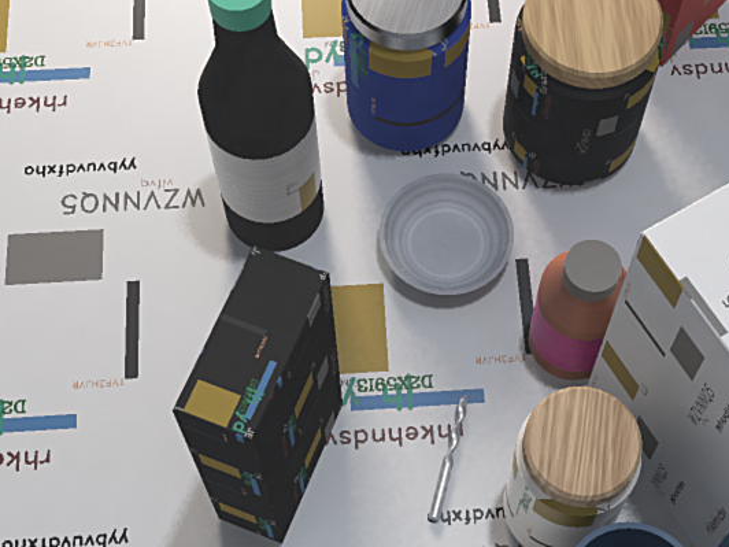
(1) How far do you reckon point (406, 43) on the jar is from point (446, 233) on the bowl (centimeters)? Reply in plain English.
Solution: Straight line: 13 cm.
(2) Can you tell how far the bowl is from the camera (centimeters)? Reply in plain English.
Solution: 87 cm from the camera.
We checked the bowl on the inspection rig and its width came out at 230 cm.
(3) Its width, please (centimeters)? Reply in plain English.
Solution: It looks closer to 8 cm, so I'd double-check that 230 cm.
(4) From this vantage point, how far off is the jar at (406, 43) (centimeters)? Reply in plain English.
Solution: Close to 79 cm.
